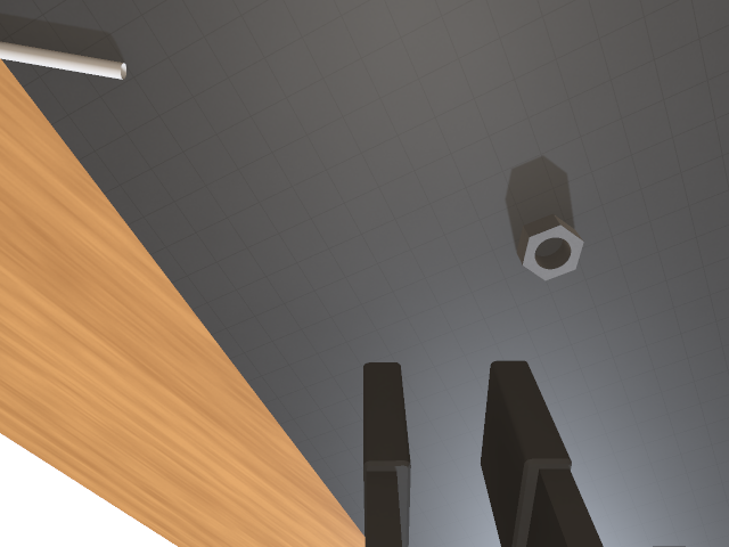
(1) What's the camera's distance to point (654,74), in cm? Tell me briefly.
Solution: Looks like 15 cm.
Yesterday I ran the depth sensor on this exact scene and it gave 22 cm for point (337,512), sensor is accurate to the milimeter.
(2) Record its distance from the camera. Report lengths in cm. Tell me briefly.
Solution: 22 cm from the camera.
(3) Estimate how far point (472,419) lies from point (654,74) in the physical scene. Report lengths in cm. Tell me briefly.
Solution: 12 cm
